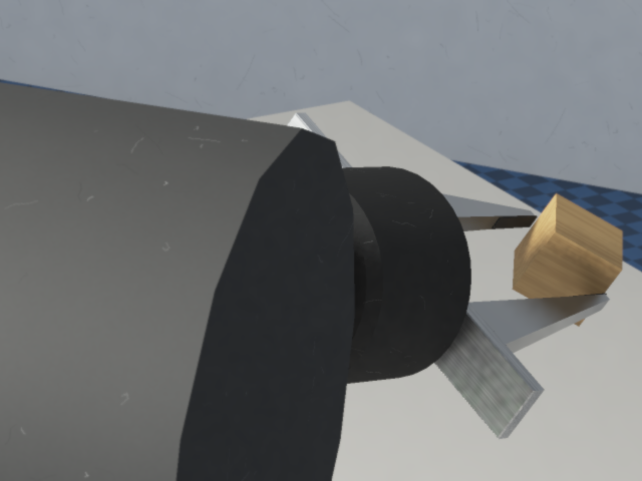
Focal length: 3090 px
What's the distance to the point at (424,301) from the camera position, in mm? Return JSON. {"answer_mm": 984}
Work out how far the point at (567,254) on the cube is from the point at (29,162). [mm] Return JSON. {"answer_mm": 623}
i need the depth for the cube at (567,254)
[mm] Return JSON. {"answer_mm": 1086}
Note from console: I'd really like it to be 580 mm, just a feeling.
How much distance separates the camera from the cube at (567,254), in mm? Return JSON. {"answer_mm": 1086}
